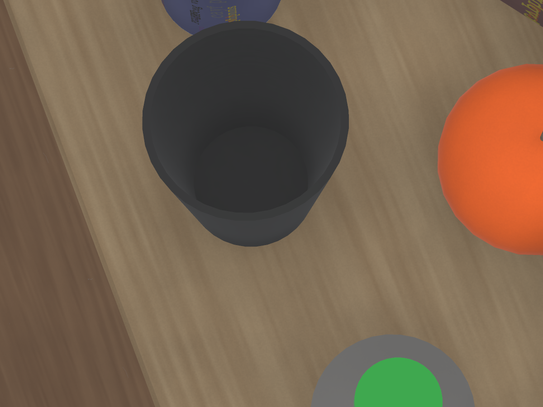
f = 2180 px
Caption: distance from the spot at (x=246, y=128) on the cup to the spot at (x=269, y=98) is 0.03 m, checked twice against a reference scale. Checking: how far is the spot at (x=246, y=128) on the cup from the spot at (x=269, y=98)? A straight line from the spot at (x=246, y=128) on the cup to the spot at (x=269, y=98) would be 0.03 m long.
